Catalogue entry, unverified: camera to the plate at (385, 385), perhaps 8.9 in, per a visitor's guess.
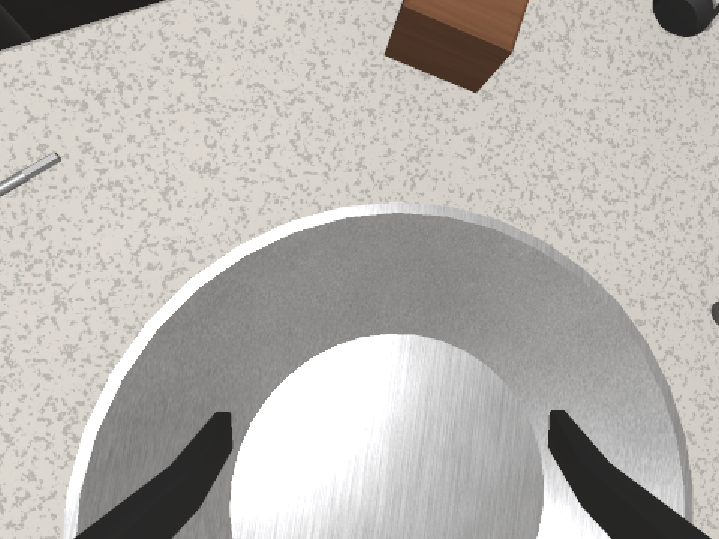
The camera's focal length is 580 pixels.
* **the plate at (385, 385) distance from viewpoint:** 7 in
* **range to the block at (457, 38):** 6.4 in
